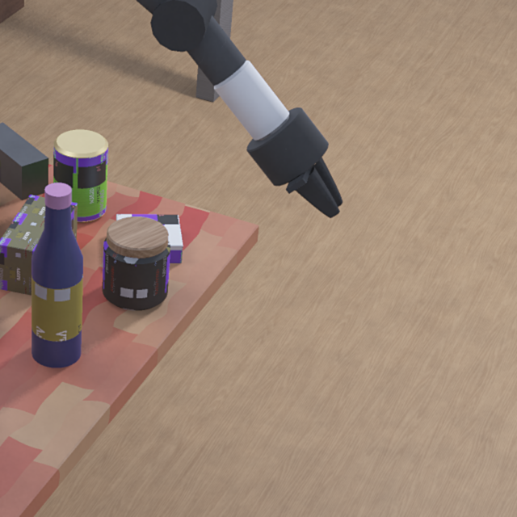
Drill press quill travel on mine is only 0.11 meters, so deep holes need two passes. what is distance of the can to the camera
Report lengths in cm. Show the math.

Physical size ≈ 7.2 cm
Edges: (53, 176), (107, 176)
Apparent size = 107 − 53 = 54 px
Focal length ≈ 1510 px
Distance from the camera = focal length × physical size ÷ apparent size = 1510 × 7.2 ÷ 54 = 201.3 cm
